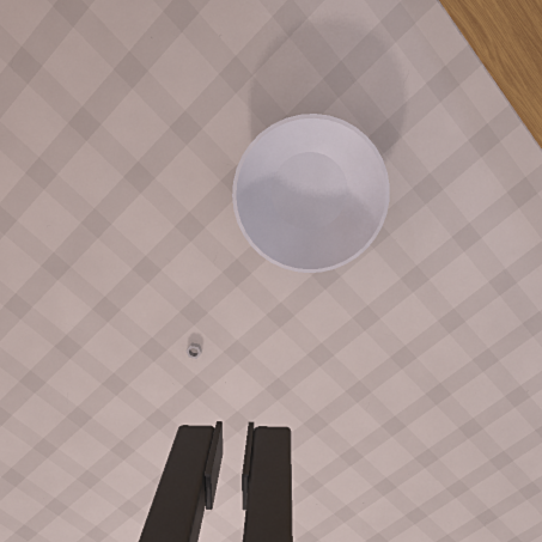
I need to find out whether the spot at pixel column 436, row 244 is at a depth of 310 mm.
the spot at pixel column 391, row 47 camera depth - 351 mm
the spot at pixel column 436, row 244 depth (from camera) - 397 mm
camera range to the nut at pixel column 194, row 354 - 436 mm
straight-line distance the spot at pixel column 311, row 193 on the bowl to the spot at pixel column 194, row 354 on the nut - 189 mm
